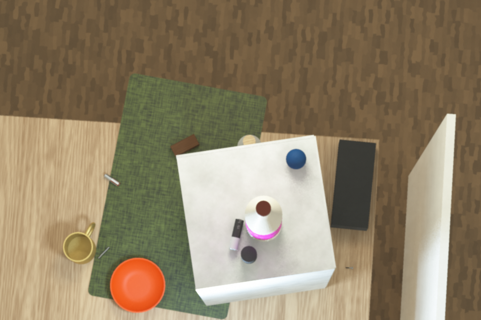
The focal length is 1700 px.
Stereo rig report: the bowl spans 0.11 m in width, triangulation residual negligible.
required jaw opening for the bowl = 0.11 m.
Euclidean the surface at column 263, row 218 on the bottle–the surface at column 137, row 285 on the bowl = 0.76 m.
